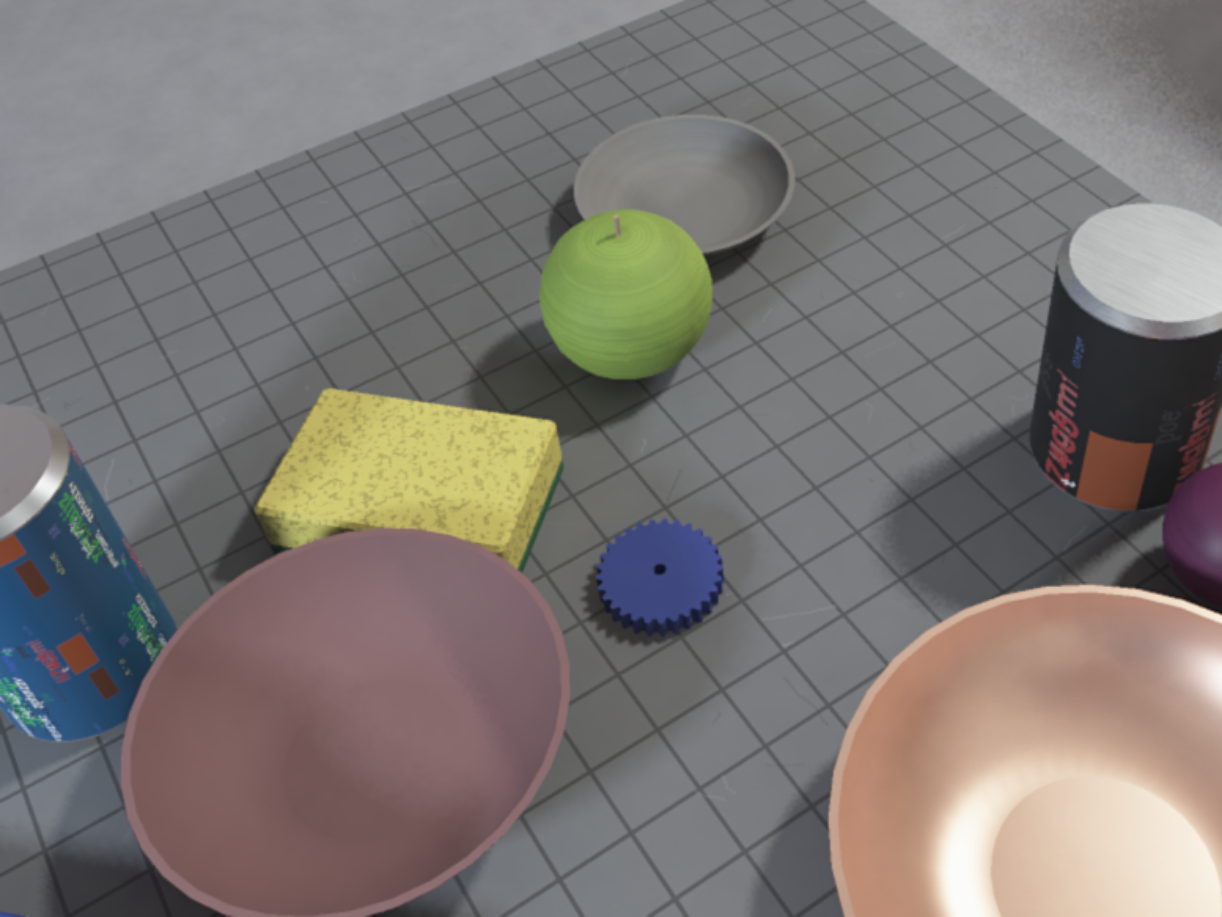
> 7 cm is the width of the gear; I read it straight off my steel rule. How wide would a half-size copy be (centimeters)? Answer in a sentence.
That would be 3.5 cm.
